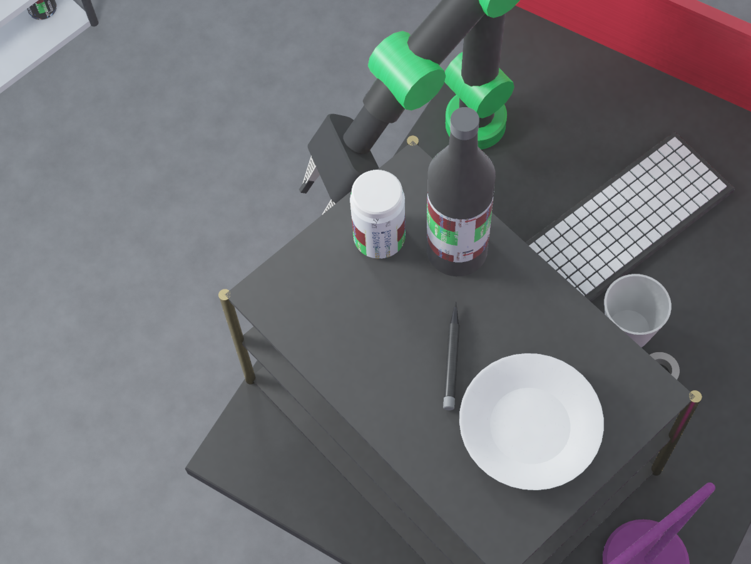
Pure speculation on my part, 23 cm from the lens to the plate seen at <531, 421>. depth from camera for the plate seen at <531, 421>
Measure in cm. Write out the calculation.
Real size ≈ 16.5 cm
Edges: (459, 421), (602, 421)
Size in the image = 602 − 459 = 143 px
Focal length ≈ 1340 px
Distance from the camera = focal length × real size / size in the image = 1340 × 16.5 / 143 = 154.6 cm
